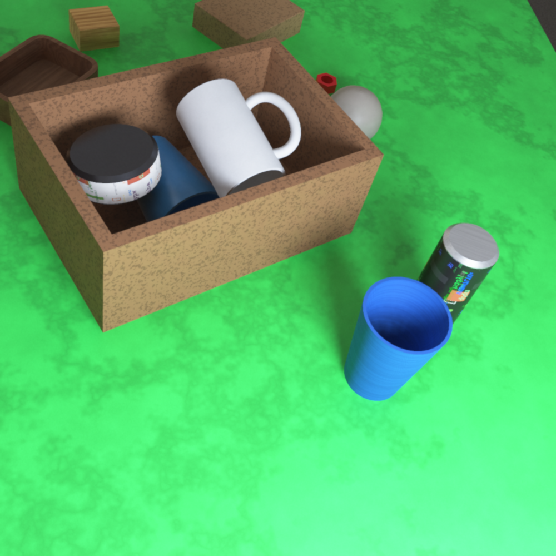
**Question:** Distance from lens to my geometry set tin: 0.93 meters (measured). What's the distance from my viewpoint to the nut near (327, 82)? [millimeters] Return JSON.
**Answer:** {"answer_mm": 968}

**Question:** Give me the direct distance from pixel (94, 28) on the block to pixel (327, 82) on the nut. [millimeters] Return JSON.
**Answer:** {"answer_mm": 305}

